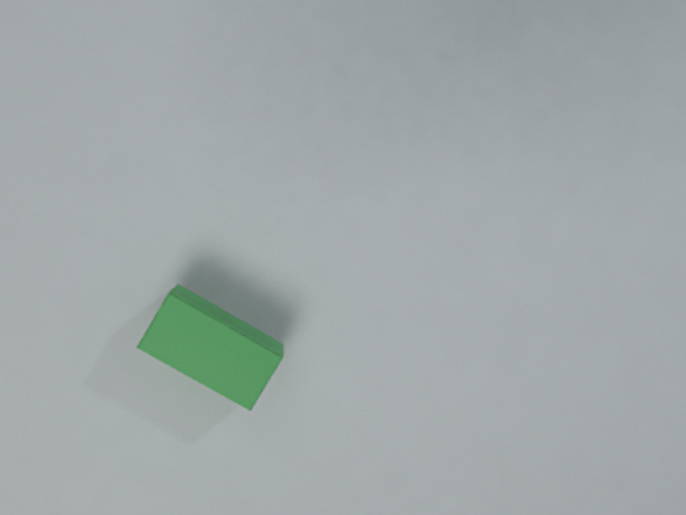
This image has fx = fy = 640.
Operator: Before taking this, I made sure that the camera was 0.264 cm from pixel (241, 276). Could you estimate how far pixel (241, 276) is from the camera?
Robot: Roughly 0.264 metres. The 0.264 cm figure must have the wrong number or unit.
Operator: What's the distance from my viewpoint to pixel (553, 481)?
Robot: 0.286 metres
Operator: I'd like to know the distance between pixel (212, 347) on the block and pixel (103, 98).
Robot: 0.107 metres
